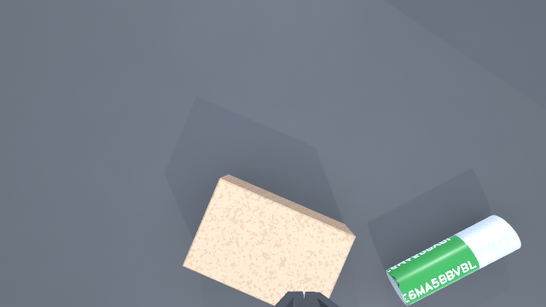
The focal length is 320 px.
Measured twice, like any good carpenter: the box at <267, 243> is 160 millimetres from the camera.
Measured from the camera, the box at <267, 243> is 160 millimetres away.
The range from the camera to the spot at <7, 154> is 192 millimetres.
